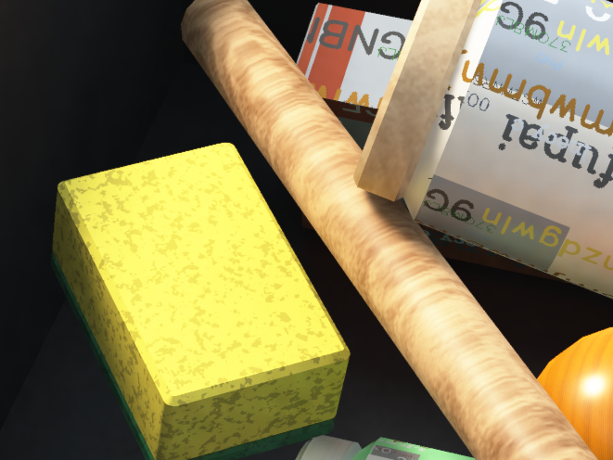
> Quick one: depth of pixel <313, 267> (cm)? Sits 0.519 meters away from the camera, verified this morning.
51.9 cm
